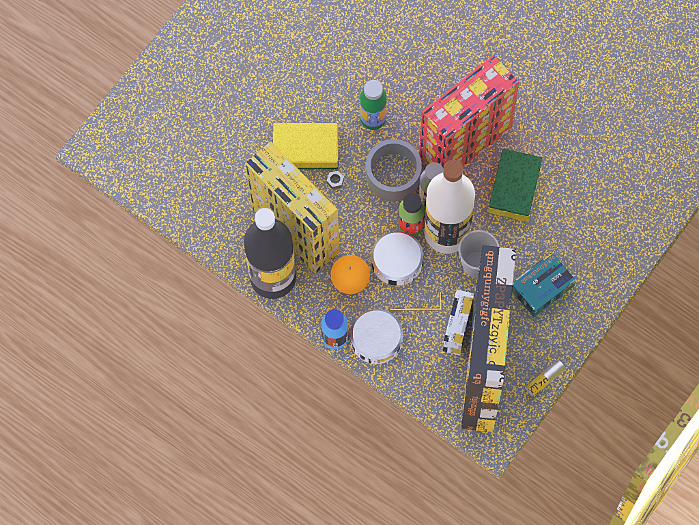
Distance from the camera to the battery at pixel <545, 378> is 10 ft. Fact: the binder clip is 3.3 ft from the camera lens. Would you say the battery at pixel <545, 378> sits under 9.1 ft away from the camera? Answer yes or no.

No.

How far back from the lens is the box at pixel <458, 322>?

9.9 ft.

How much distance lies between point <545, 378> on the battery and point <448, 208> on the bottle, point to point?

0.9 ft.

